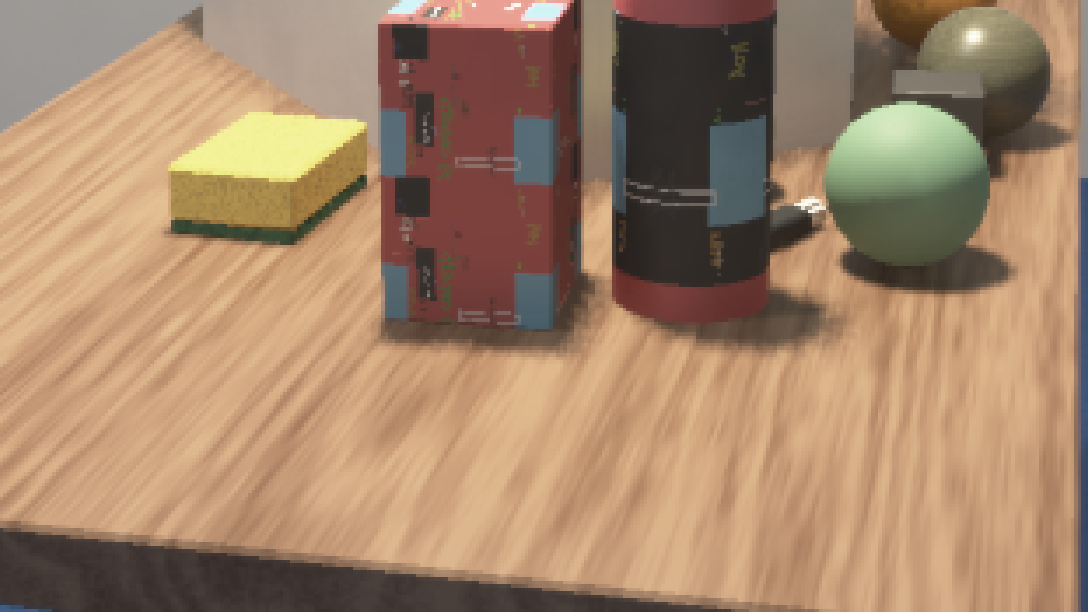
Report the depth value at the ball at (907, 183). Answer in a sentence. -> It's about 94.7 centimeters away.
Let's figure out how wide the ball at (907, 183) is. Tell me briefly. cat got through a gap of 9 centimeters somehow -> Around 6.3 centimeters, I'd say.
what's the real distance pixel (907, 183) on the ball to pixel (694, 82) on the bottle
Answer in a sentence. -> My estimate is 11 centimeters.
